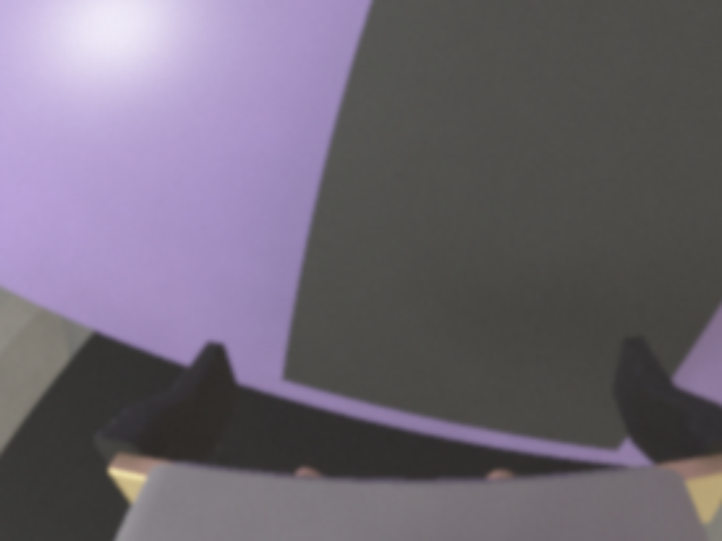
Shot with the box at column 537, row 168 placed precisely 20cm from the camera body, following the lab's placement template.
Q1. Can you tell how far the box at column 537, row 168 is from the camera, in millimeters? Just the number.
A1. 200

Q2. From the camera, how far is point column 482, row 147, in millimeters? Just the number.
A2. 200

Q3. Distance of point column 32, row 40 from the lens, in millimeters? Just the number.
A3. 238

